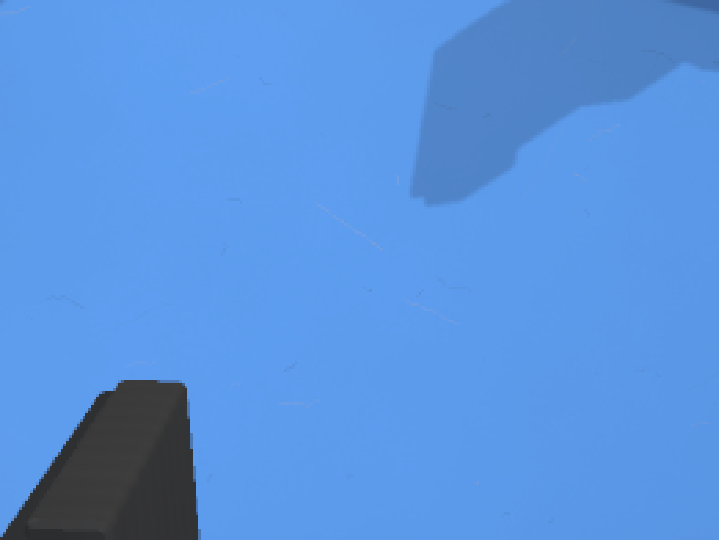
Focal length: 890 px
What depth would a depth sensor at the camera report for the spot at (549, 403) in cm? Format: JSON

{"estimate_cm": 16}

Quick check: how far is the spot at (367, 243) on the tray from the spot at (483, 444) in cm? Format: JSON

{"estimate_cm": 4.1}

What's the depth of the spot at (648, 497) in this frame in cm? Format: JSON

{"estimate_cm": 16.5}

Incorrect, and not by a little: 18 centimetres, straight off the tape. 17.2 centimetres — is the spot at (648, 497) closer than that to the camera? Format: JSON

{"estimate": false}

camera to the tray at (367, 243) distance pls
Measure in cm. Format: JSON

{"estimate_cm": 16.7}

